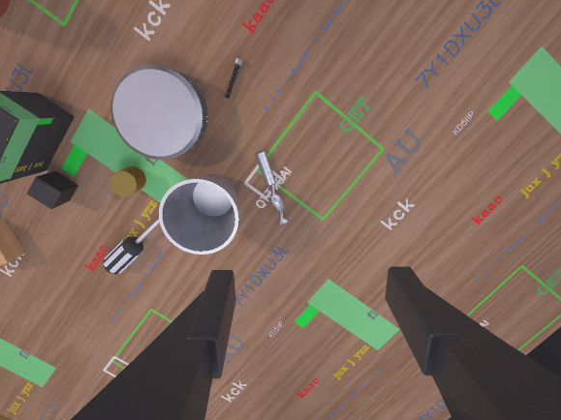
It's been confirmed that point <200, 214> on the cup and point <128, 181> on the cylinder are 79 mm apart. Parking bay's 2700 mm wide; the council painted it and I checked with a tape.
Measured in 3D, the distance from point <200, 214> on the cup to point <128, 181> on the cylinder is 79 mm.
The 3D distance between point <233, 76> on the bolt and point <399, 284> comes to 285 mm.
